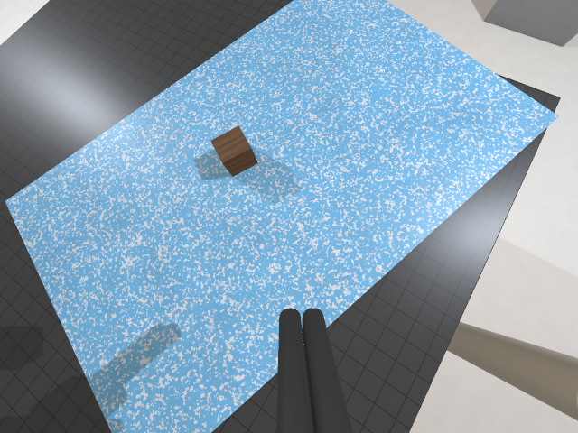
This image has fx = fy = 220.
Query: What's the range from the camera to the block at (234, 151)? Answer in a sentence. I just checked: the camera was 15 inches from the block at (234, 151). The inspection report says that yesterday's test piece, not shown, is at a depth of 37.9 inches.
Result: The distance from the camera to the block at (234, 151) is 15 inches.
